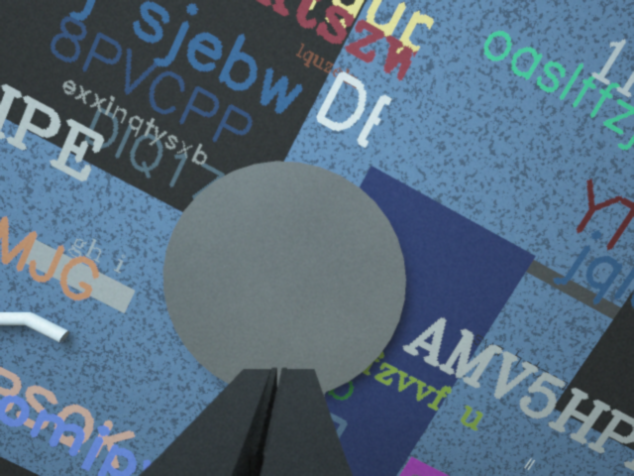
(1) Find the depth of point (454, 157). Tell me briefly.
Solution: Roughly 139 mm.
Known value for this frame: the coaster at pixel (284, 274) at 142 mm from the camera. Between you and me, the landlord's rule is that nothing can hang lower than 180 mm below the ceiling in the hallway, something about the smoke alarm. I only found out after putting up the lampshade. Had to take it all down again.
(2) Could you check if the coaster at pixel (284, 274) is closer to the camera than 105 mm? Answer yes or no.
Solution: No.
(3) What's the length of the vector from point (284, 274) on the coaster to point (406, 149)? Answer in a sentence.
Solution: It comes to 63 mm.
